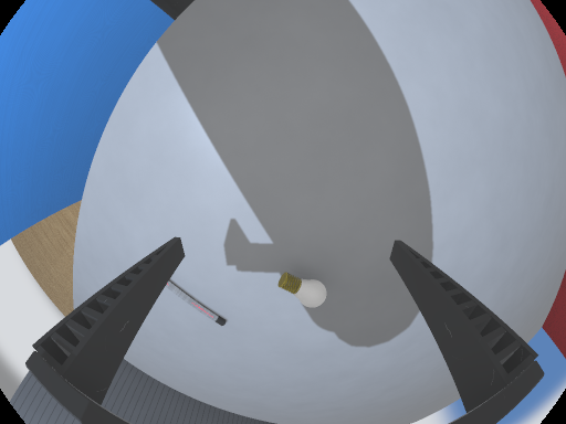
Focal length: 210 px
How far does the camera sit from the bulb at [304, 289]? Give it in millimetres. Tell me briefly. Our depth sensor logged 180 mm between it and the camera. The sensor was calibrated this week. Depth: 180 mm.
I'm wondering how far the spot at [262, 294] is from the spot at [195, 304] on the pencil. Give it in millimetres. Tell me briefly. I get 84 mm.
